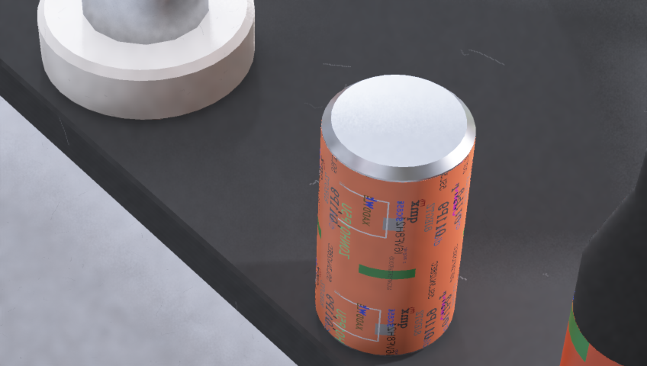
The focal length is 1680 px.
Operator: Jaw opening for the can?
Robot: approx. 0.064 meters
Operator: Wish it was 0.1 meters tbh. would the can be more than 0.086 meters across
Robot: no
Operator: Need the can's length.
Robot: approx. 0.132 meters
